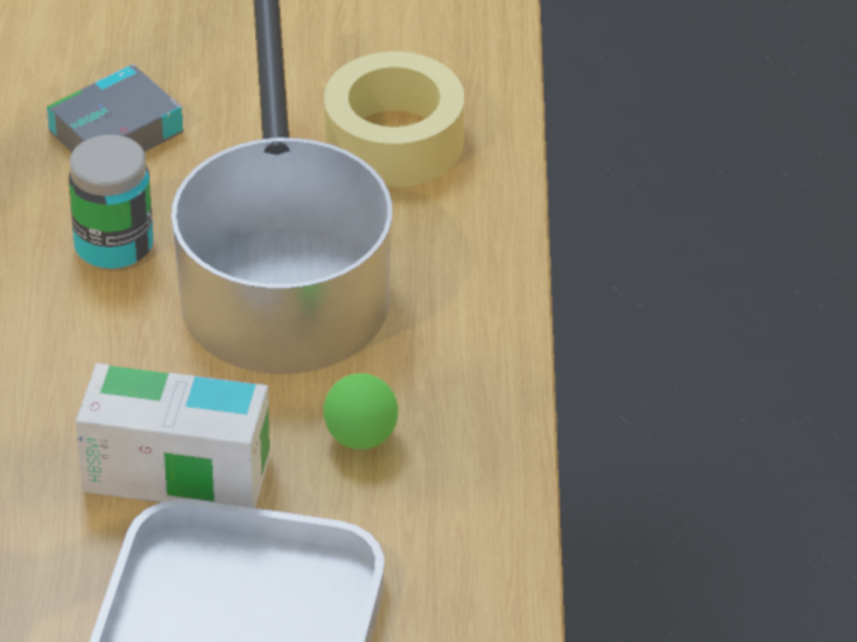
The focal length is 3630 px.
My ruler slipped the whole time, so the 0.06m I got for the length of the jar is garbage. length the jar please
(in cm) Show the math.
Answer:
Depth ≈ 287.1 cm
Endpoints: (105, 135), (115, 268)
Apparent span = sqrt((115 - 105)^2 + (268 - 135)^2) = 133 px
Physical span = depth * apparent span / focal length = 287.1 * 133 / 3630 = 10.5 cm
